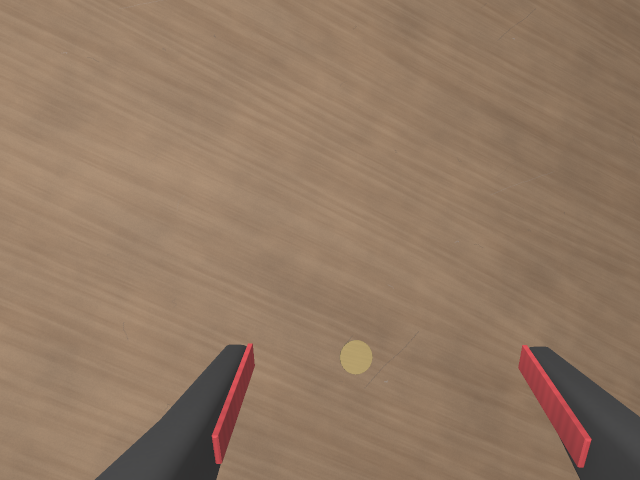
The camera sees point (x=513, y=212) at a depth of 13 in.
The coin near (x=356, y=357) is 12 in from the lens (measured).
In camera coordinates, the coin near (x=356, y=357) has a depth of 12 in.
